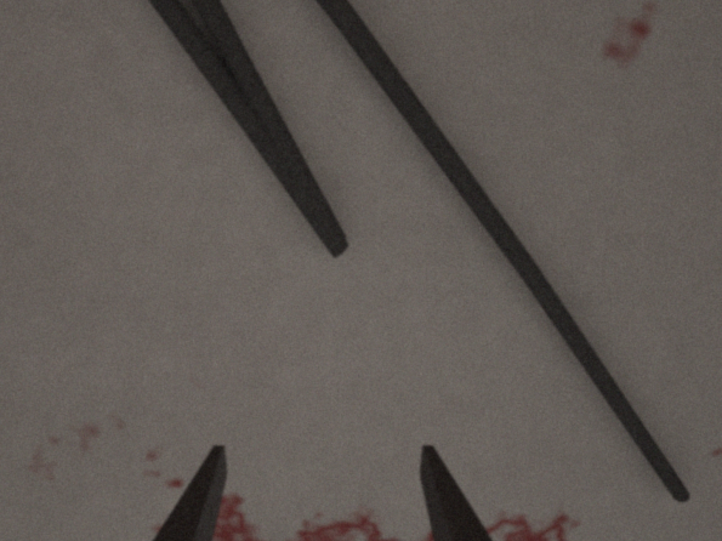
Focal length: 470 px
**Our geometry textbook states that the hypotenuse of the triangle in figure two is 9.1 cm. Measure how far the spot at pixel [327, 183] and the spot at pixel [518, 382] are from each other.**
10.6 cm

